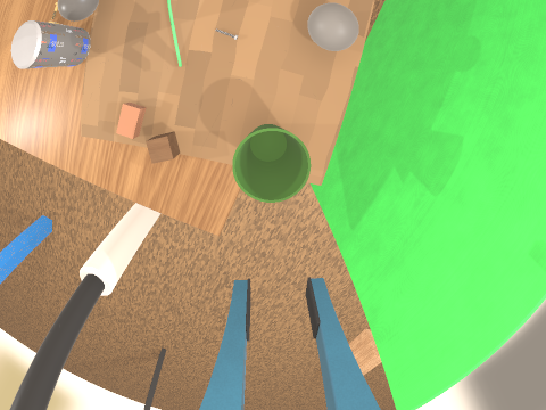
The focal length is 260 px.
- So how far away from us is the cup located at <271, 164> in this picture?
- Roughly 14.7 inches
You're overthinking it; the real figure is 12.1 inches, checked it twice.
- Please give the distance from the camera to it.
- 12.1 inches
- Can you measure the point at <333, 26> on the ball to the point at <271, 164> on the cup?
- Roughly 6.8 inches
